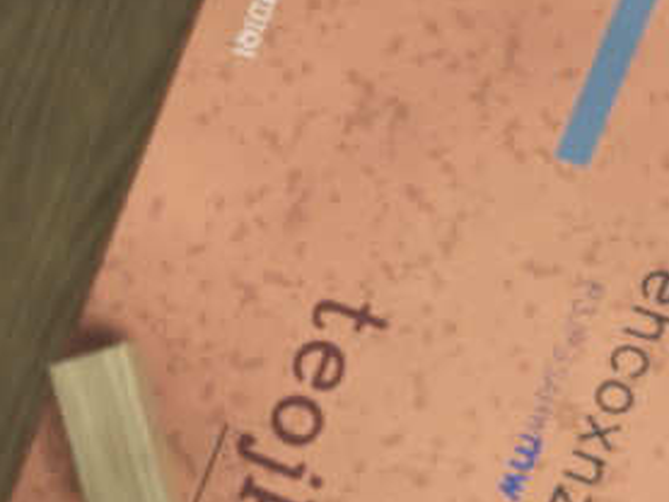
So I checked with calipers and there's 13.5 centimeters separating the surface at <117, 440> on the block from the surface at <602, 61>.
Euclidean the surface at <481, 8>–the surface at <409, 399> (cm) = 8.9
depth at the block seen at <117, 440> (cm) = 20.4
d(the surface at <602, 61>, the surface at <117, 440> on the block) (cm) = 13.5
